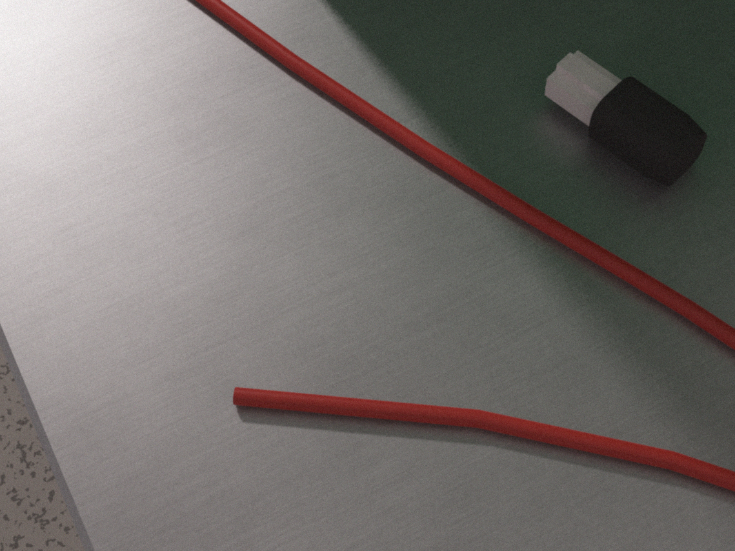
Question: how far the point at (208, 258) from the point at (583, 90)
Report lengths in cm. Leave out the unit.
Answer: 10

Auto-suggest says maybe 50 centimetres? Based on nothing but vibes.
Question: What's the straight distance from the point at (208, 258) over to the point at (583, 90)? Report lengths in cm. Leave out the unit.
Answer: 10

